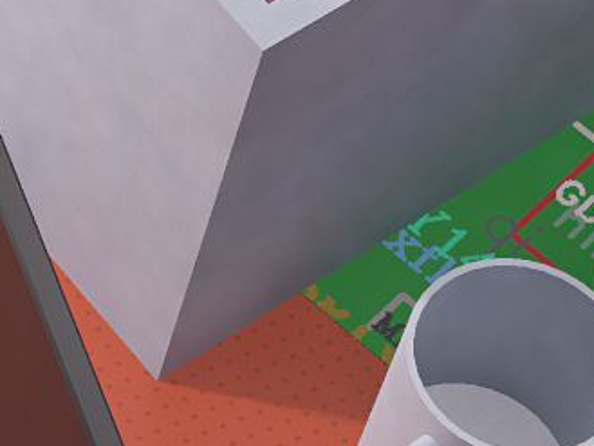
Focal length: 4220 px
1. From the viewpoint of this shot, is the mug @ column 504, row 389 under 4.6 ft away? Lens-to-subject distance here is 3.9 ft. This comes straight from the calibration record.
yes
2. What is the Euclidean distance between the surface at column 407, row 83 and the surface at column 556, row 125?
I get 0.4 ft.
